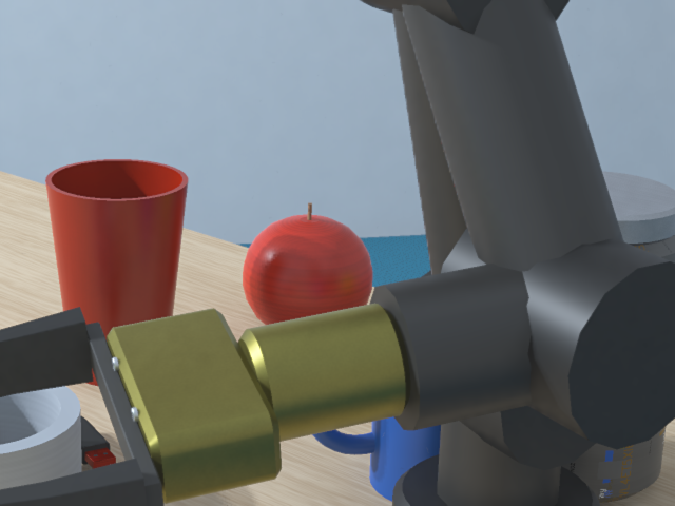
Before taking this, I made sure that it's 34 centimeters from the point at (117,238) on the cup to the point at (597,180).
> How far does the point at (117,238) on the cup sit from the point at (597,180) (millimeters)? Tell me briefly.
340mm, going by the figure you gave.
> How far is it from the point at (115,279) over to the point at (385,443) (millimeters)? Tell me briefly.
I get 185mm.
